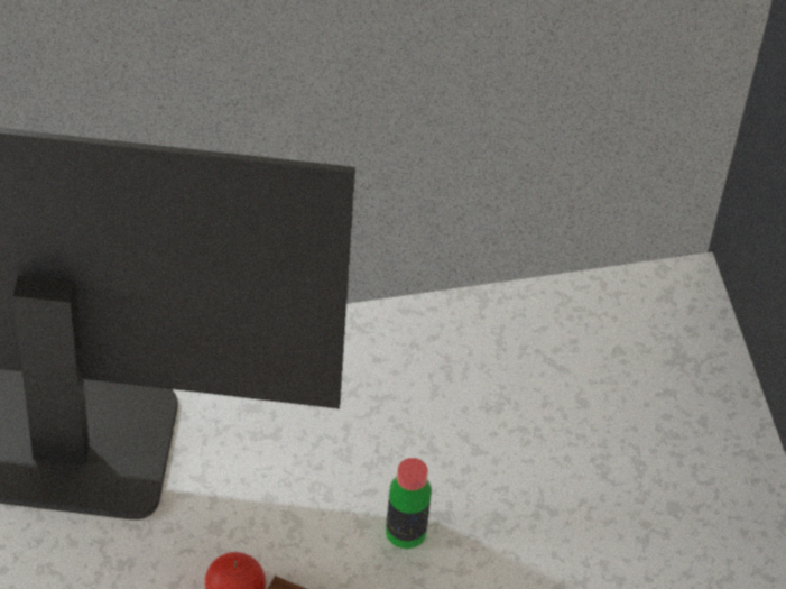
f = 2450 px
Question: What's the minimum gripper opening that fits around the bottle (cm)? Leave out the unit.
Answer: 4

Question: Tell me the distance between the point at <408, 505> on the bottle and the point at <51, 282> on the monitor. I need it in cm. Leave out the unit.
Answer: 42

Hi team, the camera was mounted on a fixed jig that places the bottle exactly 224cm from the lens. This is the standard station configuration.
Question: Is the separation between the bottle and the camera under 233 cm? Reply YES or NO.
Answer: YES

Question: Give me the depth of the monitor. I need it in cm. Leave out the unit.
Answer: 214

